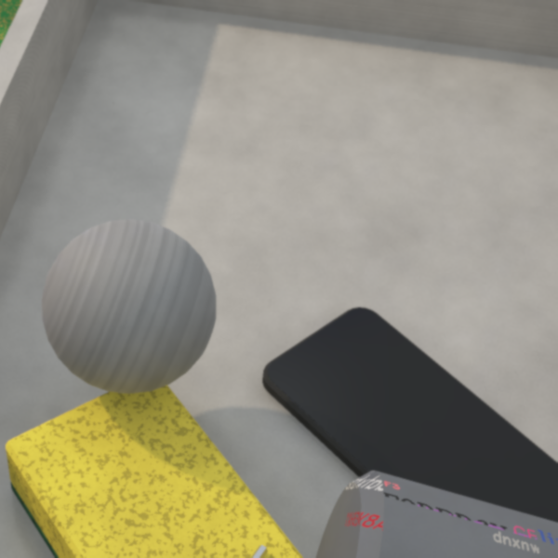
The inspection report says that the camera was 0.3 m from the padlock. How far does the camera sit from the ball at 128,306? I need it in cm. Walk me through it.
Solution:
Physical size ≈ 7.0 cm
Endpoints: (42, 306), (216, 306)
Size in pixels = 216 − 42 = 174 px
Focal length ≈ 1180 px
Distance = focal length × physical size ÷ size in pixels = 1180 × 7.0 ÷ 174 = 47.5 cm
